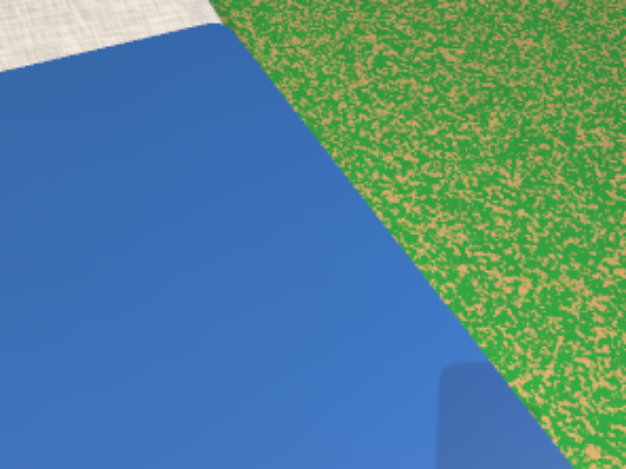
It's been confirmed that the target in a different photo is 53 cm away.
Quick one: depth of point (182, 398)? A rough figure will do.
30 cm.

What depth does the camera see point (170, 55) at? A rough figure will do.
41 cm, roughly.

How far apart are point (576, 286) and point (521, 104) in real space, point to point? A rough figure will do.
Approximately 41 cm.

